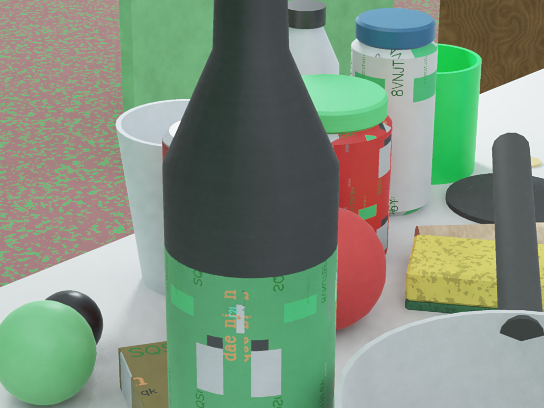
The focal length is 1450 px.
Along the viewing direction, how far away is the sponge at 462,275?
88.4 centimeters
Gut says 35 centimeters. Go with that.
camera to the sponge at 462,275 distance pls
88.4 centimeters
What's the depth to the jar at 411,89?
98.9 centimeters
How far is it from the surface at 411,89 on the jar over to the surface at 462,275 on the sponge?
16.3 centimeters
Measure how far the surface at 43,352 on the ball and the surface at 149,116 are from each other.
21.8 centimeters
